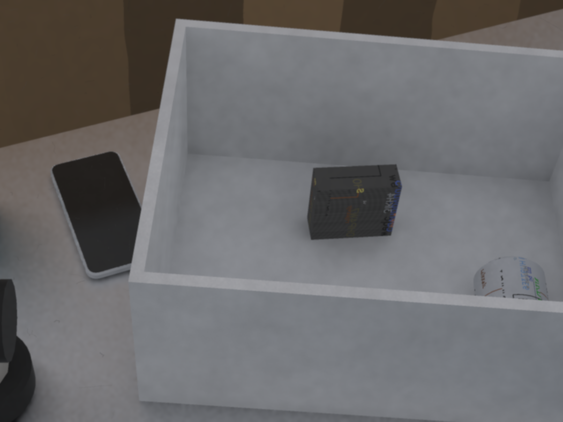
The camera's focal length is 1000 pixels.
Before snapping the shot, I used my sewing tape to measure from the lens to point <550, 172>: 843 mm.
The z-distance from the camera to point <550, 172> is 843 mm.
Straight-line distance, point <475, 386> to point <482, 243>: 169 mm.
